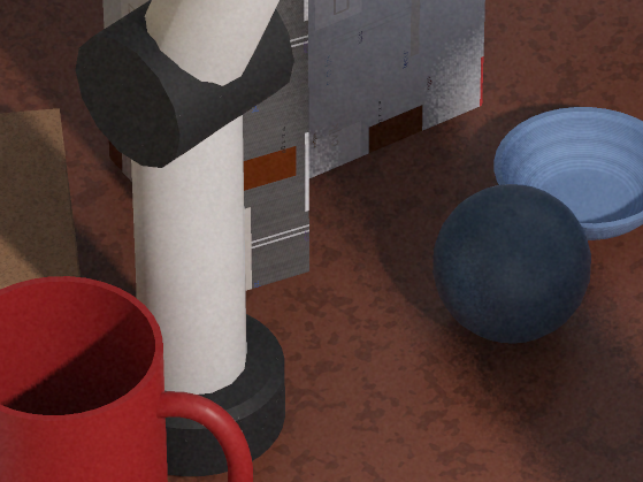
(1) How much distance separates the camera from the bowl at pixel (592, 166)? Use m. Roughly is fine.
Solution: 2 metres.
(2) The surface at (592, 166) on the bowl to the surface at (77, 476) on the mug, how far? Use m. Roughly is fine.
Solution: 0.4 metres.
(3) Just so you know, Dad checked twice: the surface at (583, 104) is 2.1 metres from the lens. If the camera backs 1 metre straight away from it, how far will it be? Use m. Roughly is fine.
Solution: 3.1 metres.
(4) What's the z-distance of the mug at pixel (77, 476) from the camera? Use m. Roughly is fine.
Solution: 1.8 metres.
